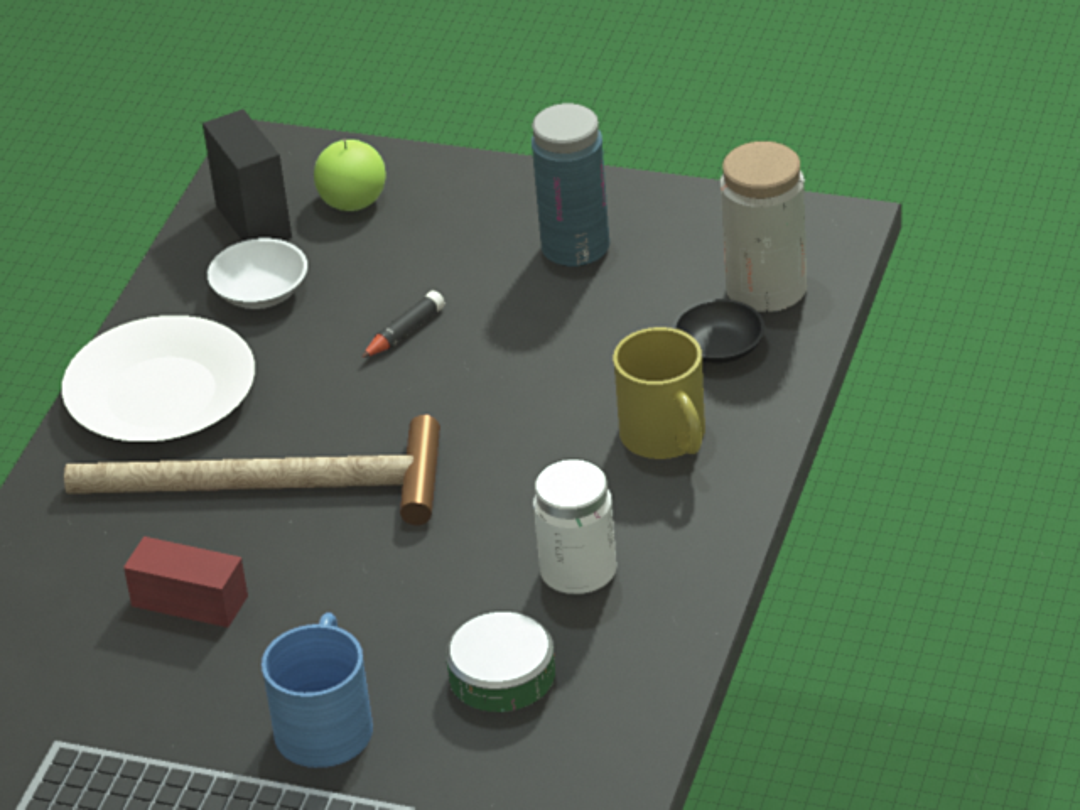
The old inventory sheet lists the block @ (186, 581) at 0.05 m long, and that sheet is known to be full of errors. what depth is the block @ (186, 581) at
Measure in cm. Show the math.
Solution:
Real span ≈ 10.3 cm
Opposite edges: (124, 567), (247, 595)
Apparent span = √((247 − 124)² + (595 − 567)²) = 126 px
Focal length ≈ 3560 px
Depth = focal length × real span ÷ apparent span = 3560 × 10.3 ÷ 126 = 291.0 cm
